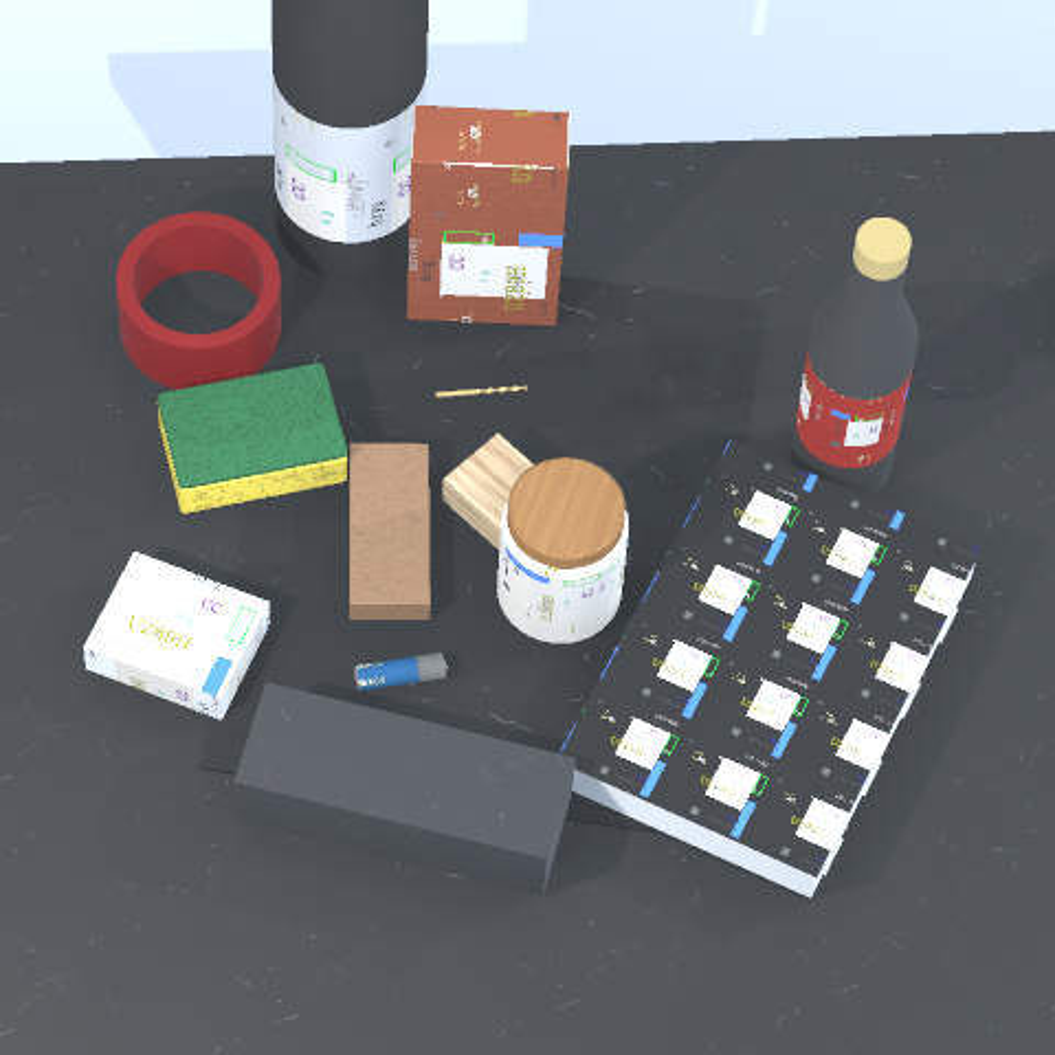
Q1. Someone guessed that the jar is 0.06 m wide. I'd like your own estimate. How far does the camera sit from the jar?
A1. about 2.35 m

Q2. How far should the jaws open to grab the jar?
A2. about 0.07 m

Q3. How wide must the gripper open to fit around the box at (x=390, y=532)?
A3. about 0.04 m

